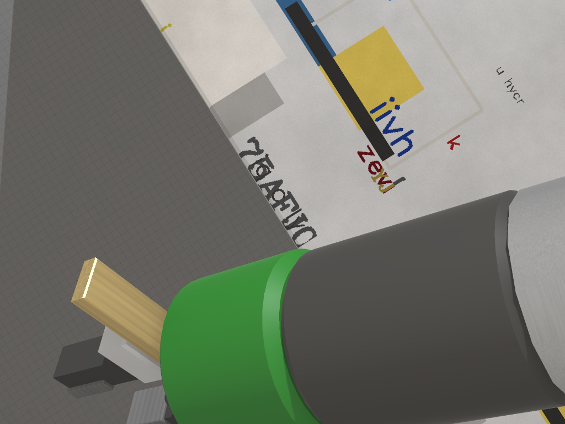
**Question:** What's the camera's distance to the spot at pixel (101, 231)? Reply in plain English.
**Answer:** Approximately 1408mm.

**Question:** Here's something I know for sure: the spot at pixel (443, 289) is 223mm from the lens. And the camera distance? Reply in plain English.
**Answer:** According to the information above, 223mm.

